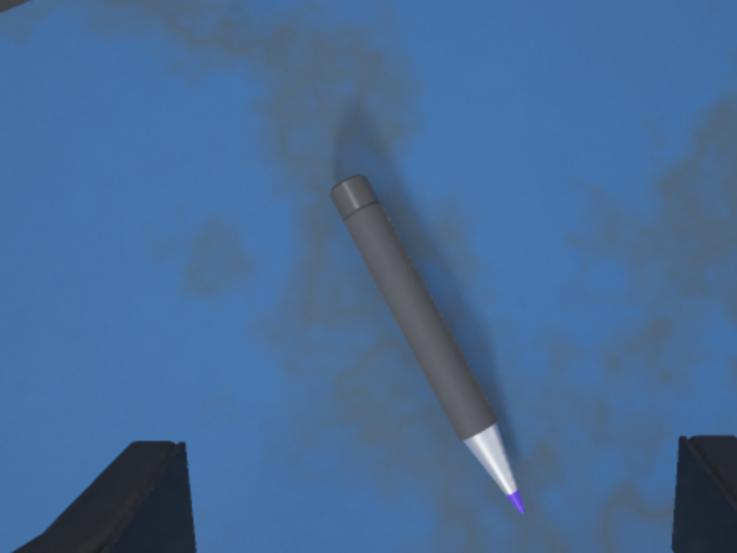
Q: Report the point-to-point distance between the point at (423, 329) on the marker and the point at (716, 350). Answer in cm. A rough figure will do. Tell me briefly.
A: I'd say 10 centimetres.
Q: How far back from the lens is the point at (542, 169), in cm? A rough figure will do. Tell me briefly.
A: It's roughly 22 centimetres from the lens.
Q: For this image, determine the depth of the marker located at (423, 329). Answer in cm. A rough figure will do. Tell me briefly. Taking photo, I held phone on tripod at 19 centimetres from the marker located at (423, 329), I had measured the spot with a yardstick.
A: That's 19 centimetres.
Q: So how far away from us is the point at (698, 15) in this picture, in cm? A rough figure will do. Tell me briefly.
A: It's 23 centimetres away.
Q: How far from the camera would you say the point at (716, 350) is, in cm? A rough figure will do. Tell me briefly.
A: The camera is 21 centimetres from the point at (716, 350).
